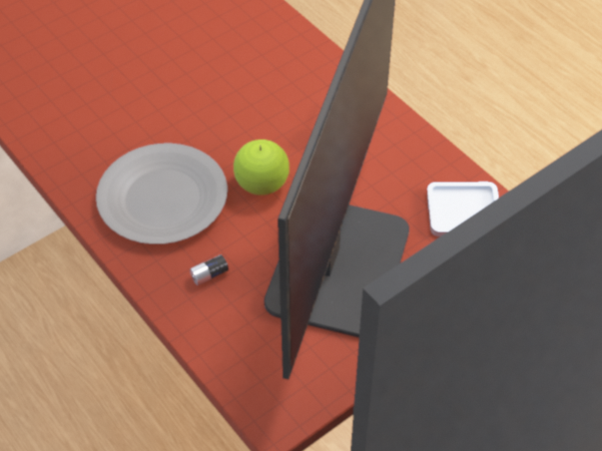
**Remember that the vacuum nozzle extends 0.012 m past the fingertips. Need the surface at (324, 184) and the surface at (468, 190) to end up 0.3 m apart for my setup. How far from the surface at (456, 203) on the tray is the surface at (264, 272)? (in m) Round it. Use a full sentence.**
Going straight from the surface at (456, 203) on the tray to the surface at (264, 272) covers 0.3 m.

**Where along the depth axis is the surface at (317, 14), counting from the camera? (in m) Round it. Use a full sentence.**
The camera depth at the surface at (317, 14) is 3 m.

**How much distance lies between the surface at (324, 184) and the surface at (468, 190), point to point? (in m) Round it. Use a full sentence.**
The surface at (324, 184) and the surface at (468, 190) are 0.5 m apart.

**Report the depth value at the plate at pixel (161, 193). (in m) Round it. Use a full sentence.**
The plate at pixel (161, 193) sits 1.6 m from the camera.

